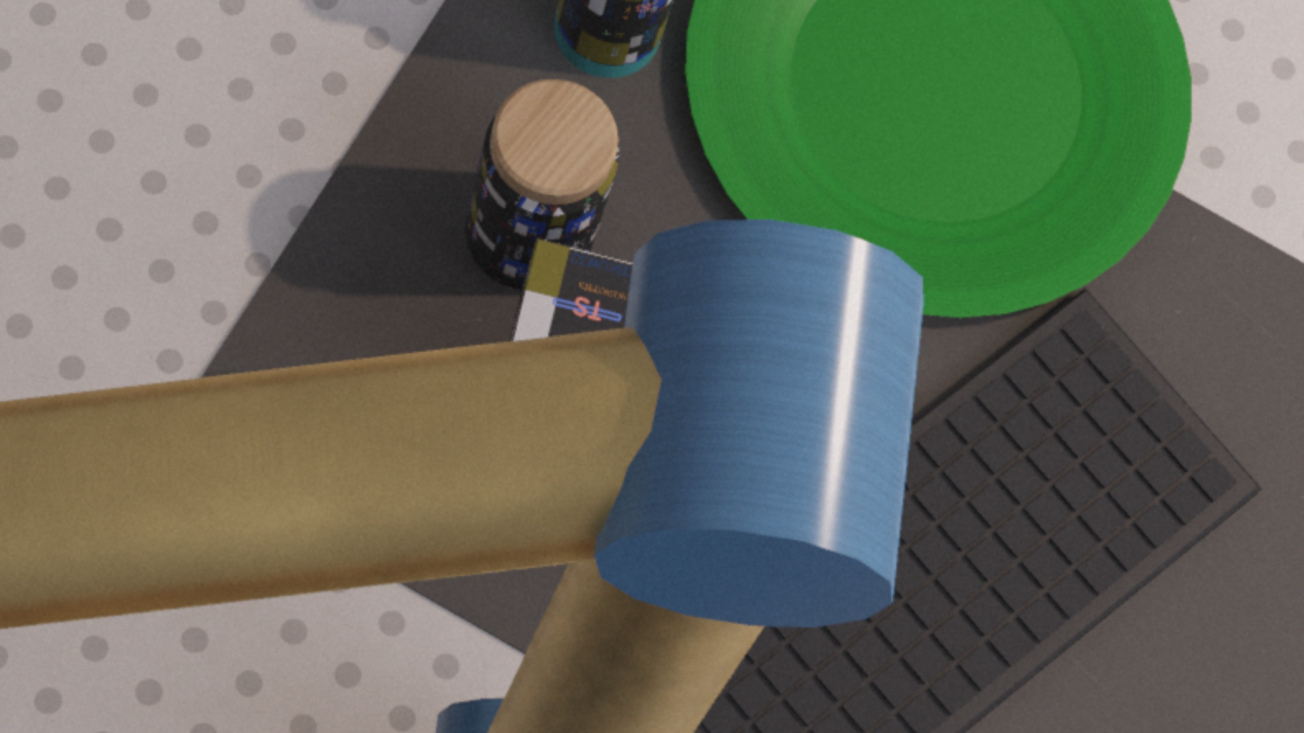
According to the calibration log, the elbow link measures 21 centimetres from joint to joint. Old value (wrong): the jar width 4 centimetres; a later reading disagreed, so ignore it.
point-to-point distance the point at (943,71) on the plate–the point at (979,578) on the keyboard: 27 centimetres
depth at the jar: 183 centimetres
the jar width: 6 centimetres
